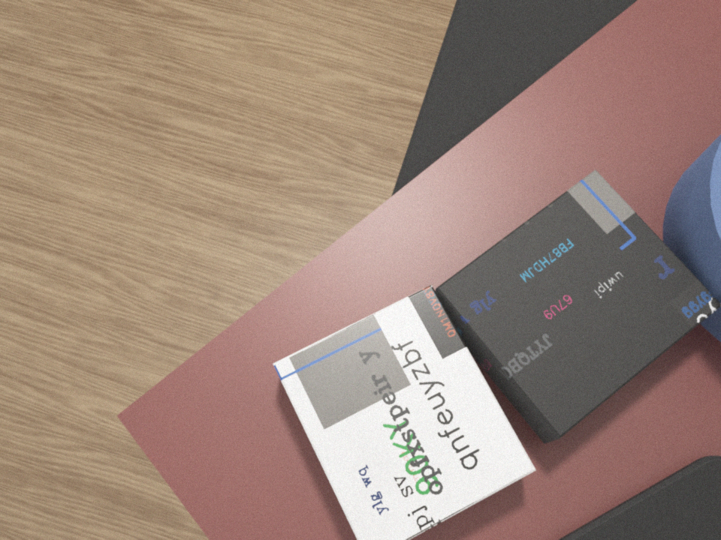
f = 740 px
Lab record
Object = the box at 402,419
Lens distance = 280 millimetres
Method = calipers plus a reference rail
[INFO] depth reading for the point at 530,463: 275 millimetres.
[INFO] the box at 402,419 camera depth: 280 millimetres.
